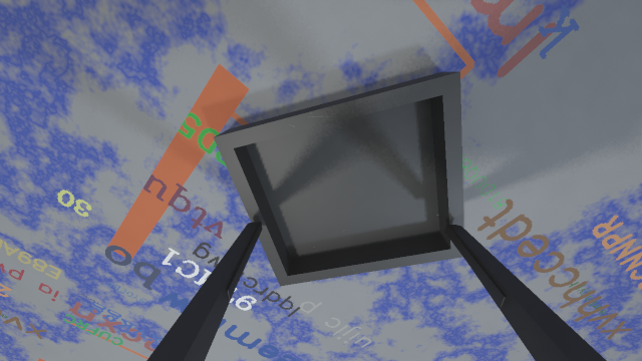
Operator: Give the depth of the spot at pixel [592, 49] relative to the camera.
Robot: 0.091 m
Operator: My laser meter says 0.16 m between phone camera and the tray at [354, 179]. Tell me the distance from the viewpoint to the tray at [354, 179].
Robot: 0.16 m
